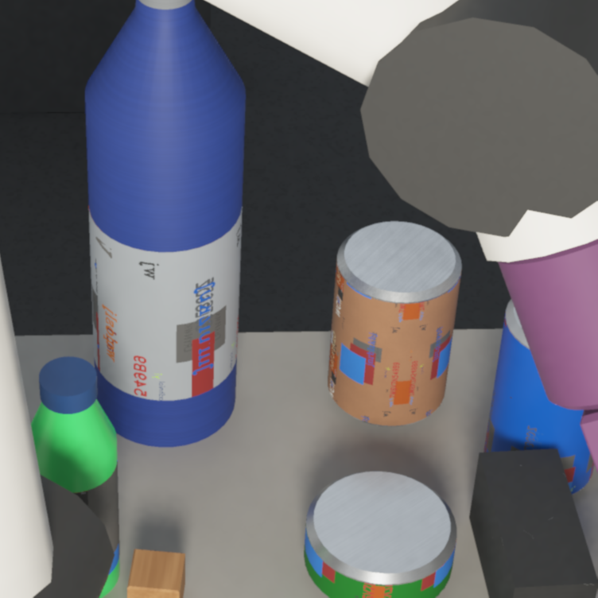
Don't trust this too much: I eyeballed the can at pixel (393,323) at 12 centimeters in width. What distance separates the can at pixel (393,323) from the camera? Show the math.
True span ~ 7.3 cm
Edge pixels: (332, 316), (453, 332)
Apparent span = sqrt((453 - 332)**2 + (332 - 316)**2) = 122 px
Focal length ~ 1880 px
Distance from the camera = focal length * true span / apparent span = 1880 * 7.3 / 122 = 112.5 cm
